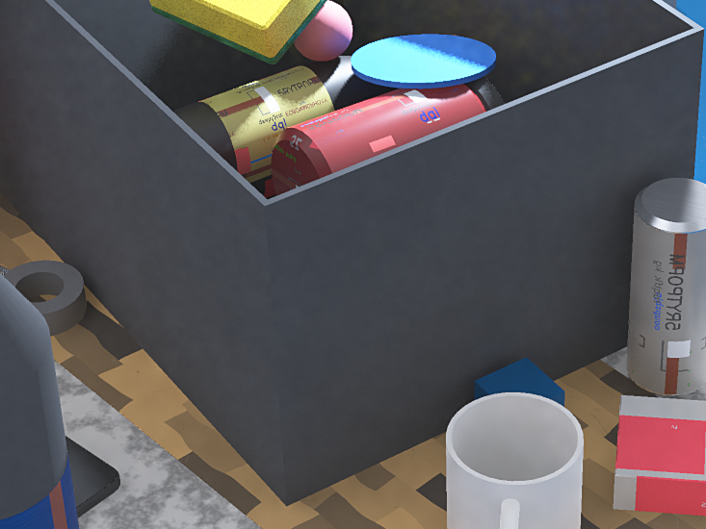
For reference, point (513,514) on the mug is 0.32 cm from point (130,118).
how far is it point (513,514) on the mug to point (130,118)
0.32 cm can't be right. It looks like about 0.32 m.

